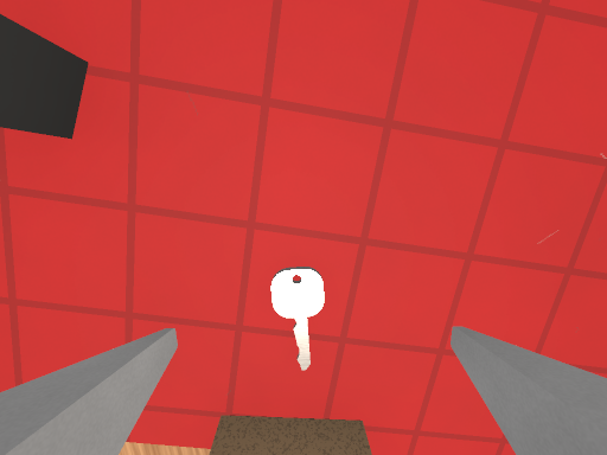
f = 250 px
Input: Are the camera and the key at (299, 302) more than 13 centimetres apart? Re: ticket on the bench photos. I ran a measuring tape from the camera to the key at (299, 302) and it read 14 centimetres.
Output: yep
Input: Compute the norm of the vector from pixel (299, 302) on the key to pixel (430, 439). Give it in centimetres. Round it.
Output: 14 centimetres
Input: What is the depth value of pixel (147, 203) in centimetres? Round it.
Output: 13 centimetres
